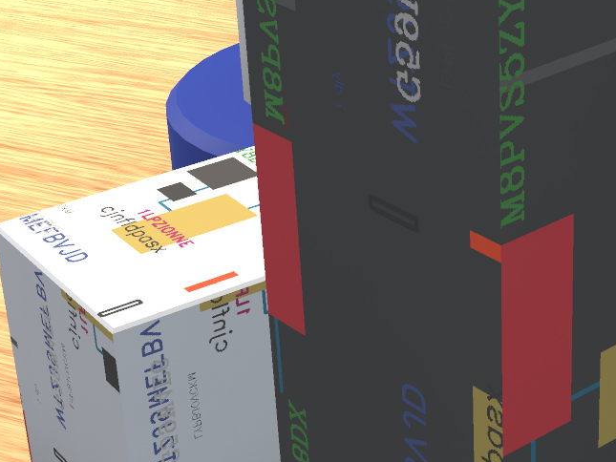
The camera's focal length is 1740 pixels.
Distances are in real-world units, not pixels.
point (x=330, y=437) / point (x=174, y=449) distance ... 11.2 cm
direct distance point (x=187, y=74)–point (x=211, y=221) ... 21.7 cm
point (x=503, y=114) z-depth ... 23.1 cm
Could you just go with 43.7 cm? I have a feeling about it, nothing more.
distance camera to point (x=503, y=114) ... 23.1 cm
